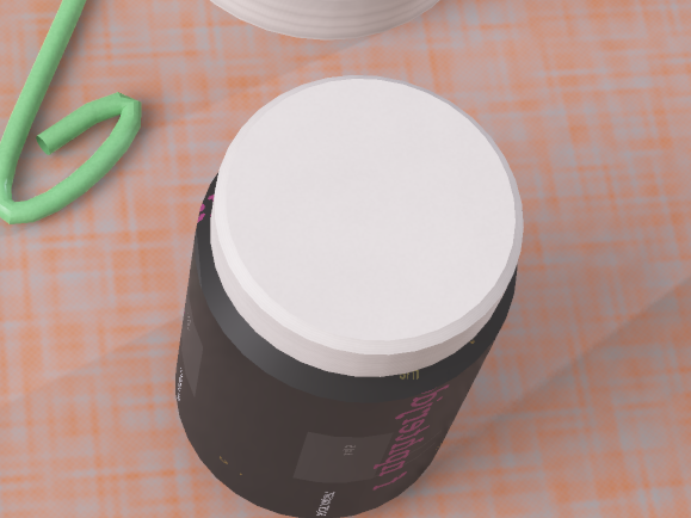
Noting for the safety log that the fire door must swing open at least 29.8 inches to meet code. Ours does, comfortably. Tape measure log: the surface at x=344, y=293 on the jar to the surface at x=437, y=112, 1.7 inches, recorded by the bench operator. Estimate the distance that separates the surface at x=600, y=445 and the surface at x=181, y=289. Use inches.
4.1
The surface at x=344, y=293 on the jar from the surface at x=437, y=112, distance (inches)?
1.7
